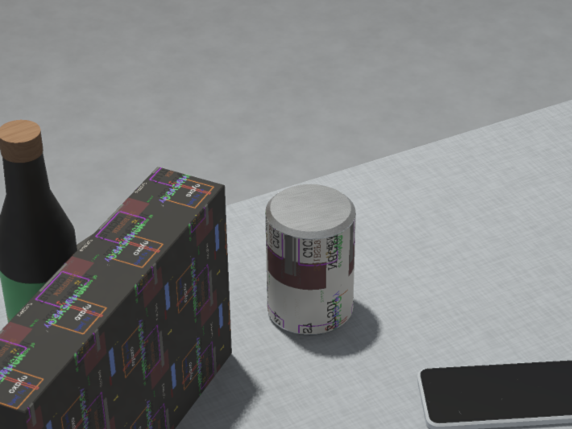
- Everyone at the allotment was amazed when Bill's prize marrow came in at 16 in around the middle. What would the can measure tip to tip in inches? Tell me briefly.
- The span of the can along its longest direction is 5 in.
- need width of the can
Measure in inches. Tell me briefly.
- The true width of the can is 2.8 in.
